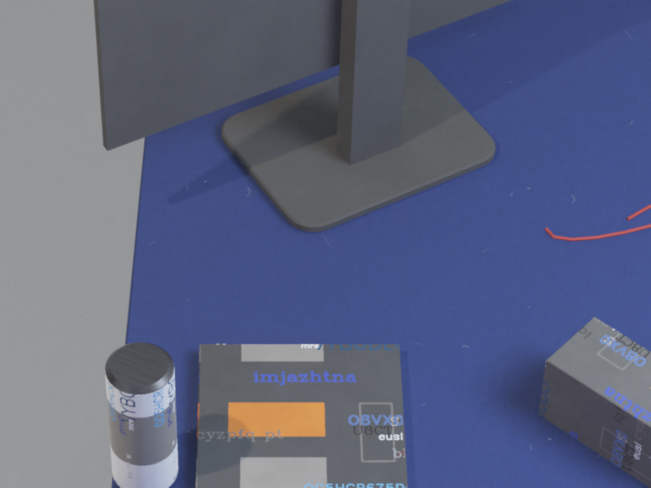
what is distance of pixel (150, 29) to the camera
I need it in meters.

1.8

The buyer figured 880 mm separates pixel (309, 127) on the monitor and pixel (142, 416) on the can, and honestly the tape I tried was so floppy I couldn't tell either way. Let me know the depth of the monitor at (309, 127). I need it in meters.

2.05

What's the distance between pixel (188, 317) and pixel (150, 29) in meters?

0.26

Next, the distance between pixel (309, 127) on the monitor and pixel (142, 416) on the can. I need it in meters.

0.46

